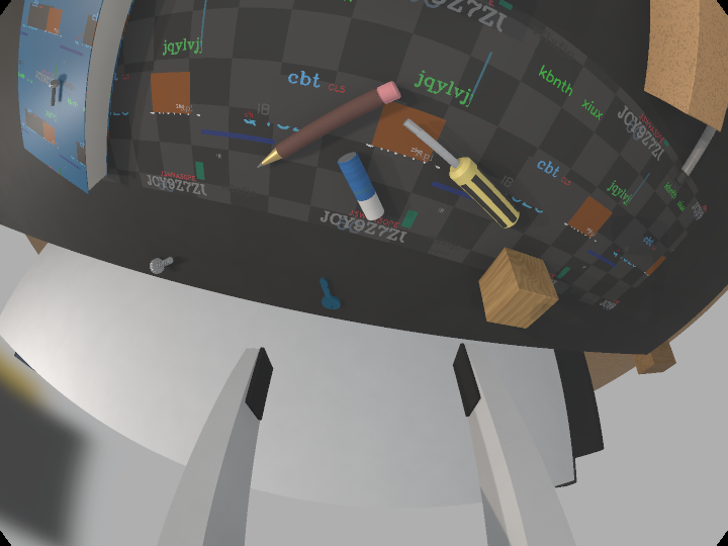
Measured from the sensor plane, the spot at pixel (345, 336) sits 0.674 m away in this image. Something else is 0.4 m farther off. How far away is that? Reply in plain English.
Going by the figure you gave, it's 1.074 m.
